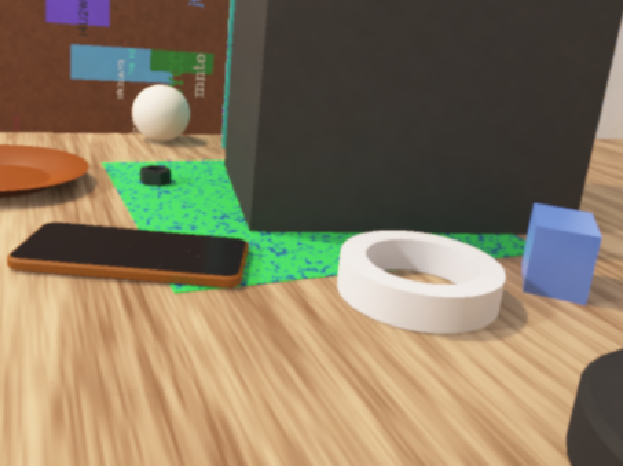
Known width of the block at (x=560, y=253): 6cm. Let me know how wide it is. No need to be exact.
6cm.
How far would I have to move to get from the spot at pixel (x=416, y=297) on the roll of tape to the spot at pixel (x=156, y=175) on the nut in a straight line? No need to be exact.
40cm.
